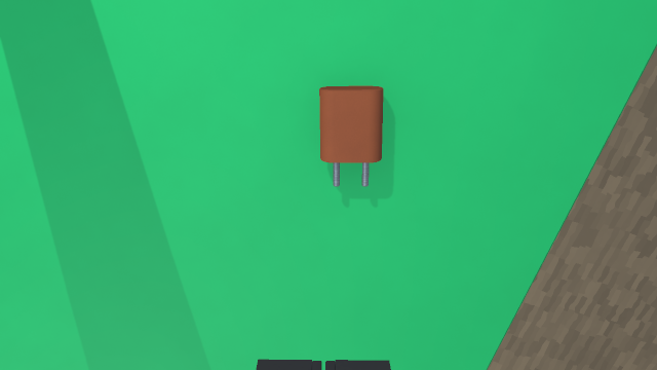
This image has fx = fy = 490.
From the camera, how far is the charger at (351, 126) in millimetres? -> about 303 mm
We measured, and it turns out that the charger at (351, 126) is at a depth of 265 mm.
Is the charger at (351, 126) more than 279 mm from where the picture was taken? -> nope
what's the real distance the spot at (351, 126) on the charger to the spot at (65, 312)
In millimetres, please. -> about 230 mm
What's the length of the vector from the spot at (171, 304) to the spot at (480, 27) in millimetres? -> about 254 mm
